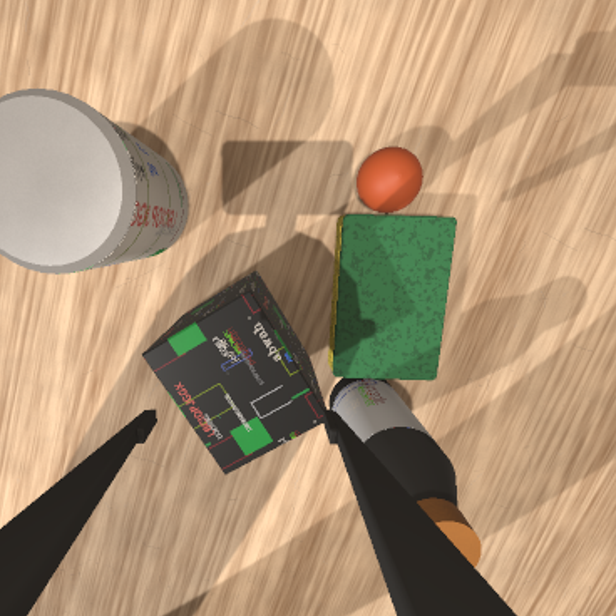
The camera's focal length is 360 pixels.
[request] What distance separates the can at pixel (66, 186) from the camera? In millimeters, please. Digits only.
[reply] 136
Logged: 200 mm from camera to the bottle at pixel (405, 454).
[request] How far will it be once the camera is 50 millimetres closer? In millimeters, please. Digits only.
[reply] 150
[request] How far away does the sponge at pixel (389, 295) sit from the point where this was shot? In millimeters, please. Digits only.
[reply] 265
